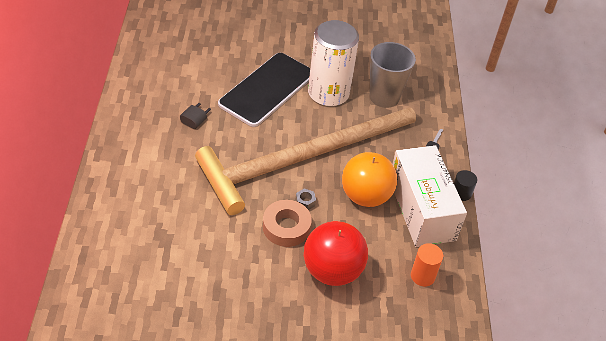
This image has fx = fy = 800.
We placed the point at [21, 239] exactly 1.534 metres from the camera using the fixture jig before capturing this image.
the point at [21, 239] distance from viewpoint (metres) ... 1.534
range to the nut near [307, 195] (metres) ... 1.274
